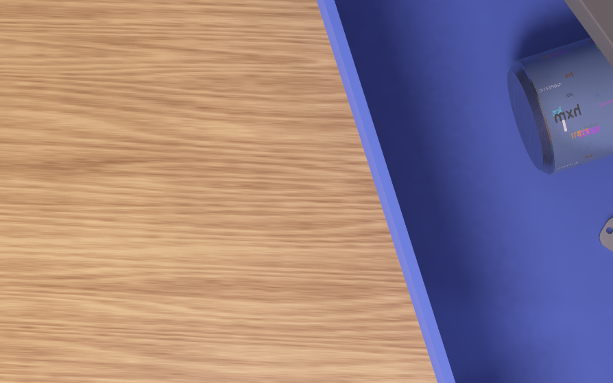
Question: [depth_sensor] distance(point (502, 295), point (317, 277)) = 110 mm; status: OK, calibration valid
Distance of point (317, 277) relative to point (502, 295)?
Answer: 110 mm

